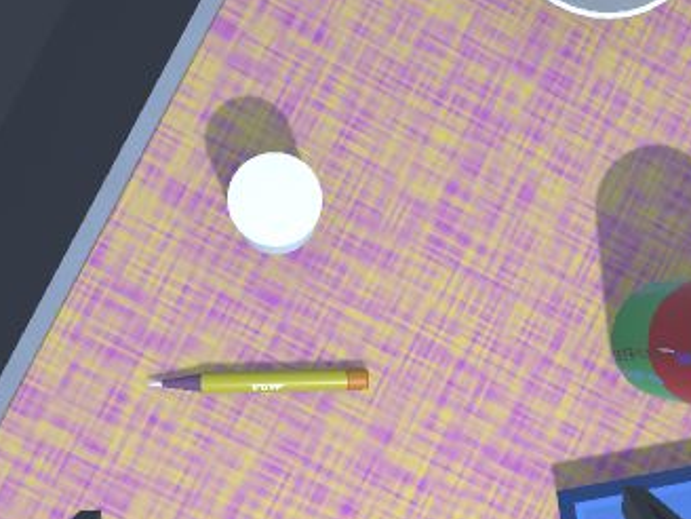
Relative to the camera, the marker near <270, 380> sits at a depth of 46.9 centimetres.
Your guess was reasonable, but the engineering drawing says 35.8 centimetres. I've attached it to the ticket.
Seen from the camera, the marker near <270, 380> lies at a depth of 35.8 centimetres.
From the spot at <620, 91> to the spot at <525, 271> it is 8.9 centimetres.
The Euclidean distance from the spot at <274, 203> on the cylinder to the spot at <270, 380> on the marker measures 7.7 centimetres.
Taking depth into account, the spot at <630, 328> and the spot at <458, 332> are 7.1 centimetres apart.
